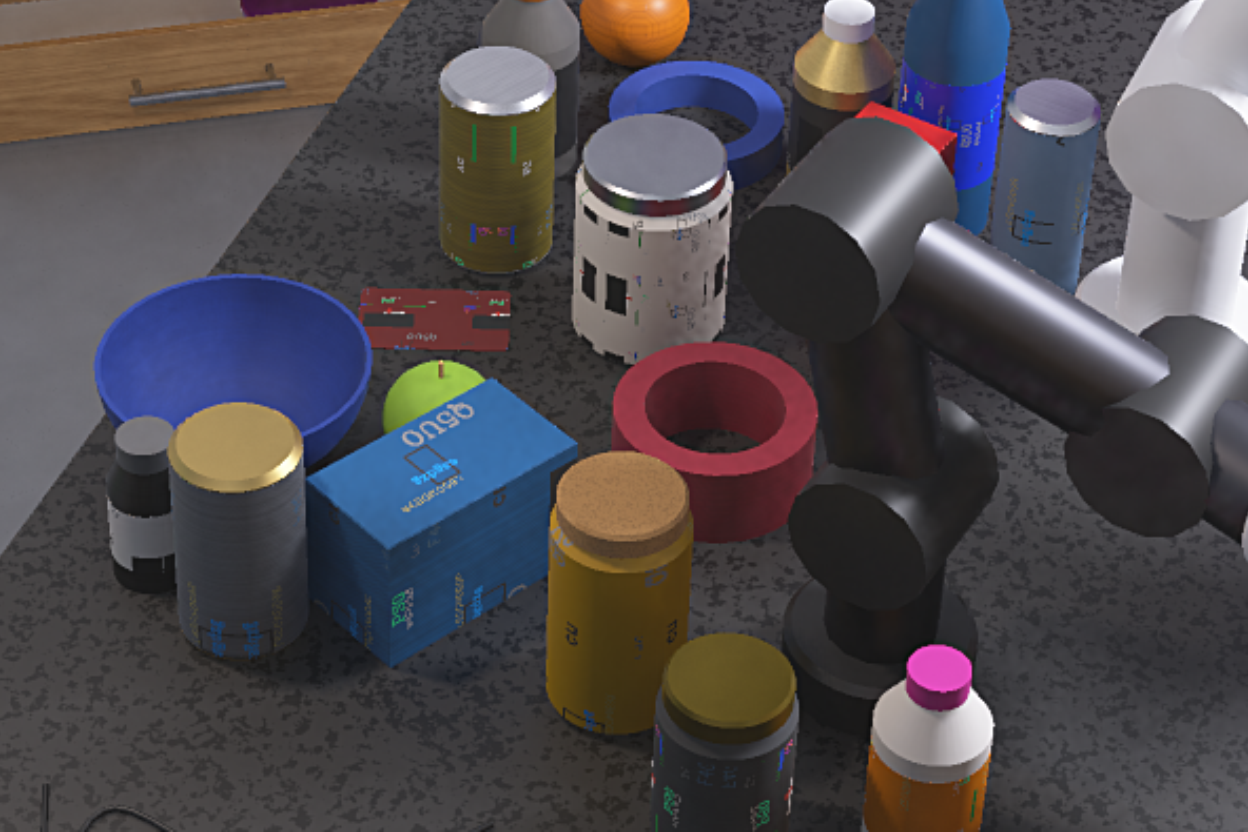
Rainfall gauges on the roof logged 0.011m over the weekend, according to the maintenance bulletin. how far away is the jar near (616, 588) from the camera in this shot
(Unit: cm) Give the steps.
True size ≈ 14.3 cm
Edges: (610, 731), (626, 452)
Apparent size = √((626 - 610)² + (731 - 452)²) = 279 px
Focal length ≈ 3380 px
Depth = focal length · true size / apparent size = 3380 · 14.3 / 279 = 173.2 cm
